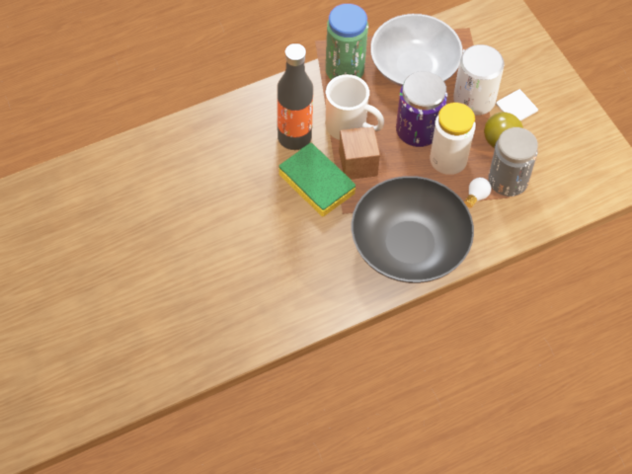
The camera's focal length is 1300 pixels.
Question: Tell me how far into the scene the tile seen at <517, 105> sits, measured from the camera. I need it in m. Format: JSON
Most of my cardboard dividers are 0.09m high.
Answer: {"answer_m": 2.27}

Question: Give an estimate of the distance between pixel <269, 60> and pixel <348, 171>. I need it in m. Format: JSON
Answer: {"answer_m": 1.37}

